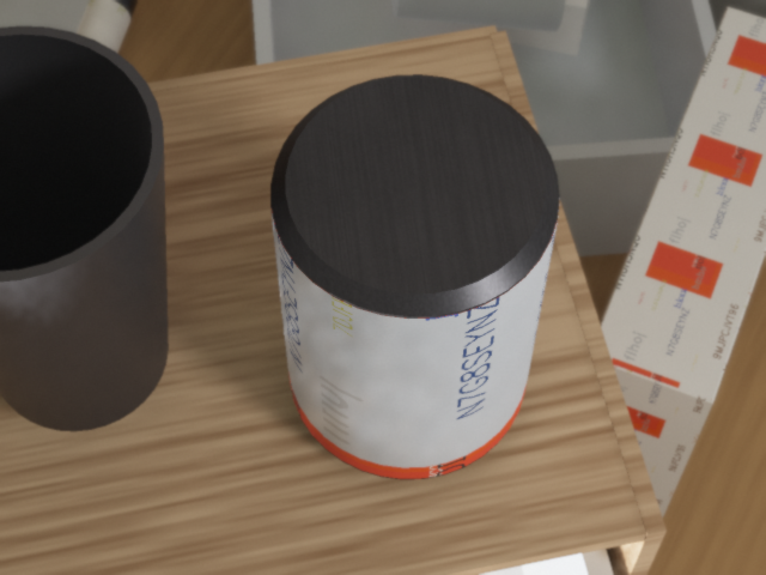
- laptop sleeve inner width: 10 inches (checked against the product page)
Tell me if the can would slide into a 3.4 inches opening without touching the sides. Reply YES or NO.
YES
